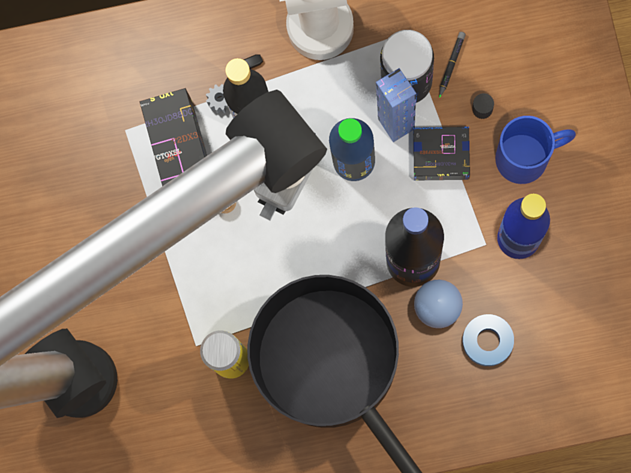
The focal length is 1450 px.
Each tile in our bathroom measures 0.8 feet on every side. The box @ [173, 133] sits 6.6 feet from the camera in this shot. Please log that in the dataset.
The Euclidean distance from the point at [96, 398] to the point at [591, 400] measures 2.2 feet.
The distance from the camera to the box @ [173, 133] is 6.6 feet.
